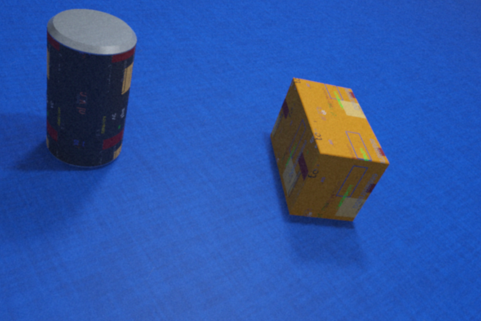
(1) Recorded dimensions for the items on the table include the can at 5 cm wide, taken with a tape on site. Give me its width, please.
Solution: 5 cm
